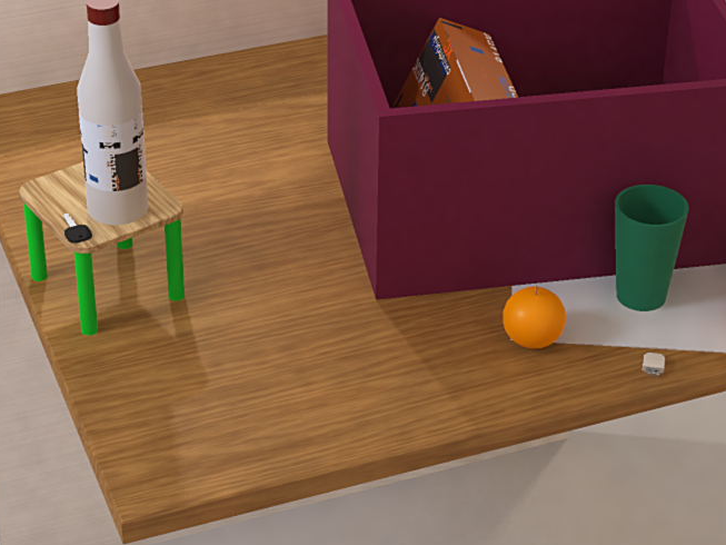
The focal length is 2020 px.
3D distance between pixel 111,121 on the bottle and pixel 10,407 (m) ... 0.84
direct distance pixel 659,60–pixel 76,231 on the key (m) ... 0.73
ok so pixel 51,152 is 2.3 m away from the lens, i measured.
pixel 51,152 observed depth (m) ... 2.3
